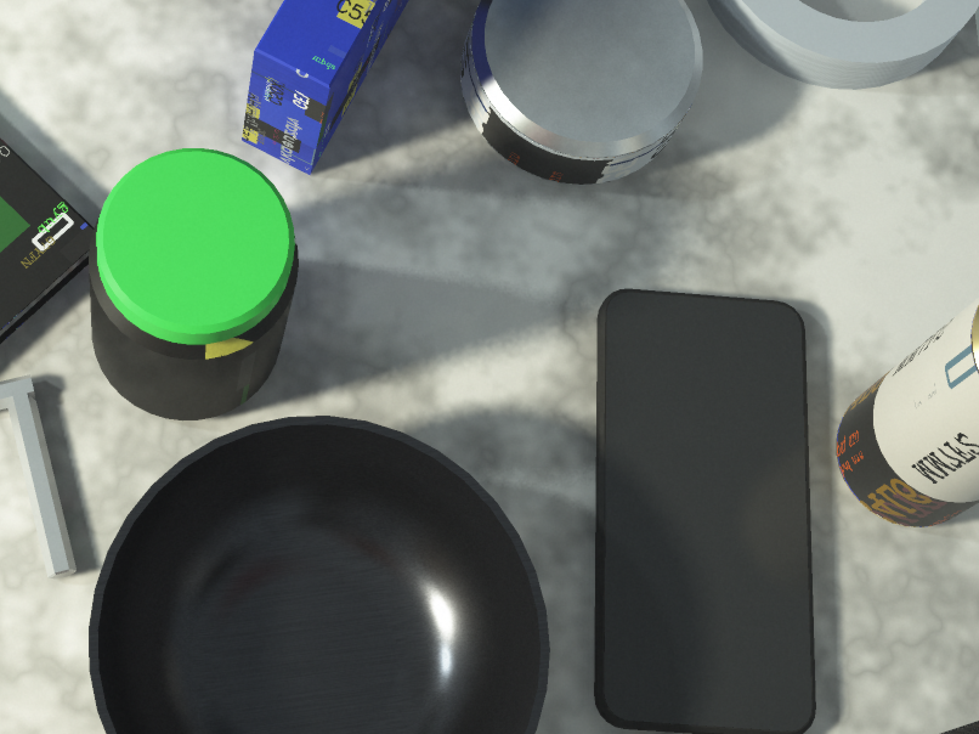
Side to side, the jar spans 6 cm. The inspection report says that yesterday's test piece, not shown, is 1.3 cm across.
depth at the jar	59 cm
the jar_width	6 cm
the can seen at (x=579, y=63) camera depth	69 cm
